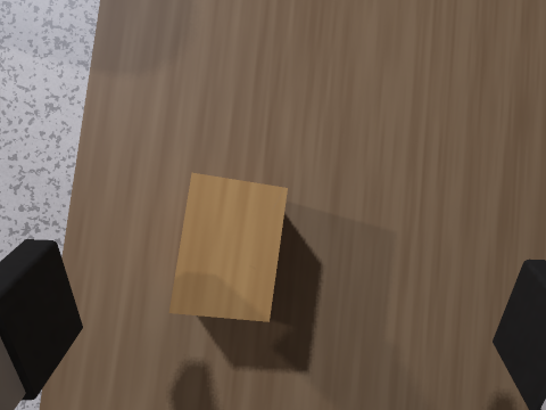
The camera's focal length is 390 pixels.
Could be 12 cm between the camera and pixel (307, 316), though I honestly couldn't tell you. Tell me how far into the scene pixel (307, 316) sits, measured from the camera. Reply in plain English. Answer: I'd estimate 15.1 cm.
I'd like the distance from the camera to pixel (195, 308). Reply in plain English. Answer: I'd estimate 11.3 cm.
